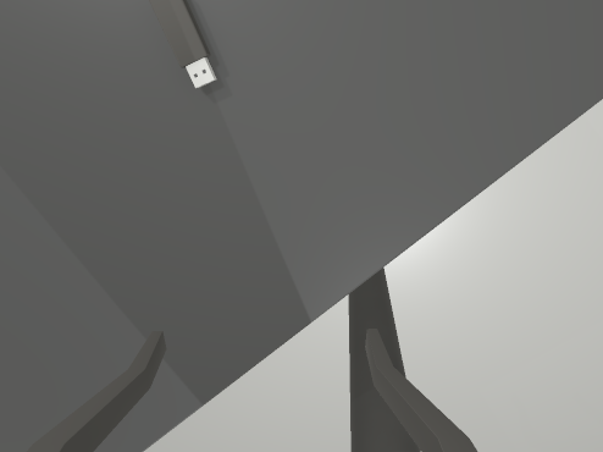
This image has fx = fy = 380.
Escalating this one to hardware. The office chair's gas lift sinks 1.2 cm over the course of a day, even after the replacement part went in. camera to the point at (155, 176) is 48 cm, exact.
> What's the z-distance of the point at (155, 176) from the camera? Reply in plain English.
The stated value is 48 cm.
